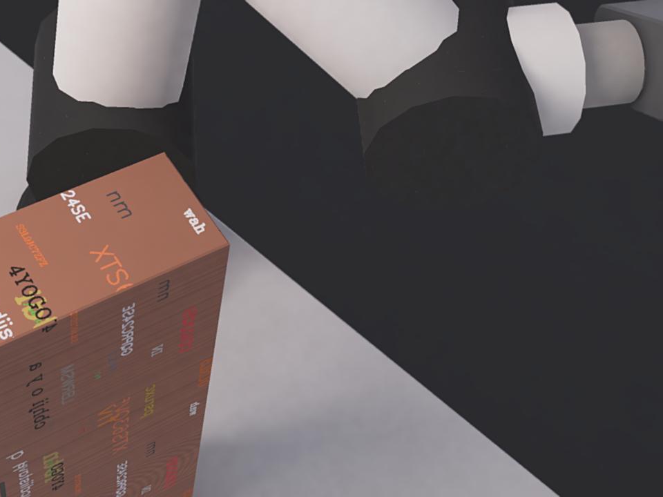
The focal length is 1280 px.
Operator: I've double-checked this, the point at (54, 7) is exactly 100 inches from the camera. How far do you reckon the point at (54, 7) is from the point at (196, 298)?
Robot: About 80 inches
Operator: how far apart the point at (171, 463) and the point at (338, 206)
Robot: About 63 inches
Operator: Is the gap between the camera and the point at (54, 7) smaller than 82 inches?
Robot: No
